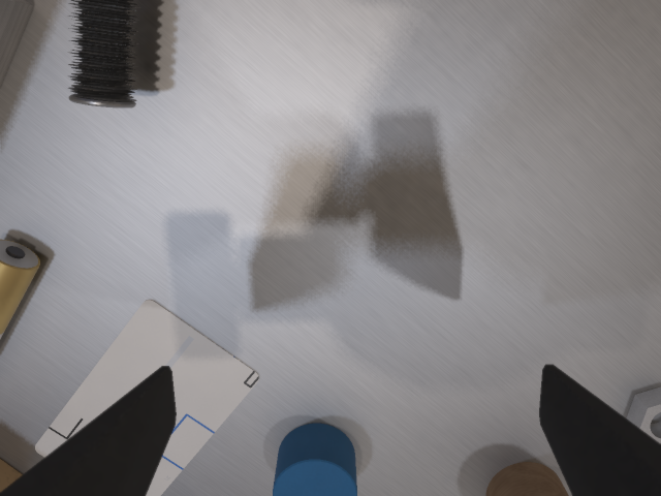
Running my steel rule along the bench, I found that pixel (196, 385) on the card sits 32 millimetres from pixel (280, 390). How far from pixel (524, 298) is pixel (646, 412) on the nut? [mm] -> It comes to 63 millimetres.
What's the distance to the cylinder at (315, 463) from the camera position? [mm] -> The camera is 212 millimetres from the cylinder at (315, 463).
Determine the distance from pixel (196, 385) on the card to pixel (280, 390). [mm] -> It comes to 32 millimetres.
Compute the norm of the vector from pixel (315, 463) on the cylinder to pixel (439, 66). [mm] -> 143 millimetres
